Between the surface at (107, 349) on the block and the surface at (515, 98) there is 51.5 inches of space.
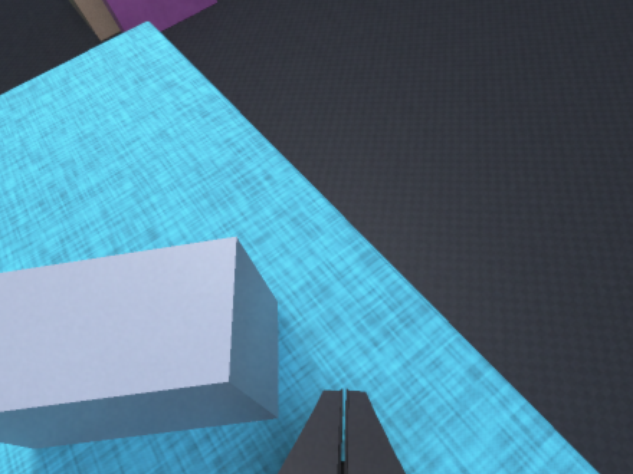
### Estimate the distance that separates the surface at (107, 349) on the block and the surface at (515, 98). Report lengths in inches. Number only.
51.5

